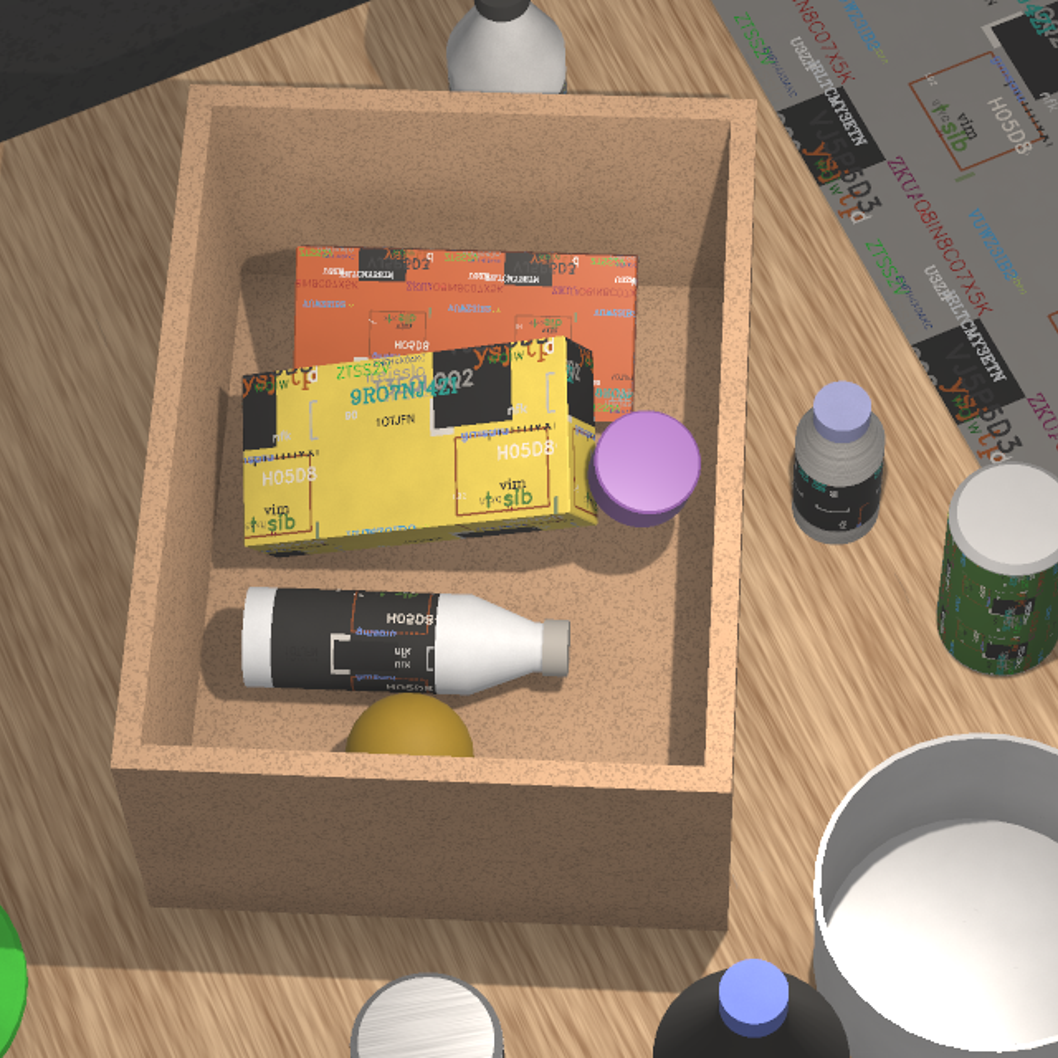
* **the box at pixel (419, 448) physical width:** 0.1 metres
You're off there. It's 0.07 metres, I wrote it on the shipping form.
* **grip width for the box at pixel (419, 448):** 0.07 metres
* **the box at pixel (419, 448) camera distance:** 1.54 metres
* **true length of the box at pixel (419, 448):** 0.14 metres
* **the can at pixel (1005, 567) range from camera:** 1.48 metres
